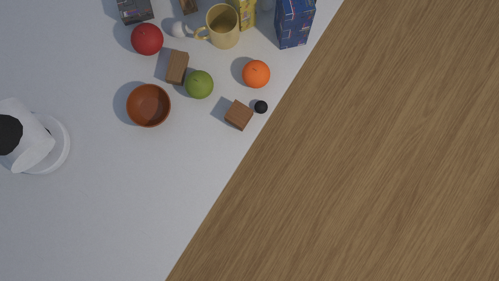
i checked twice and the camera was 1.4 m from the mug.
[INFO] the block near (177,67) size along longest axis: 0.083 m
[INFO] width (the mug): 0.087 m
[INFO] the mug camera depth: 1.4 m
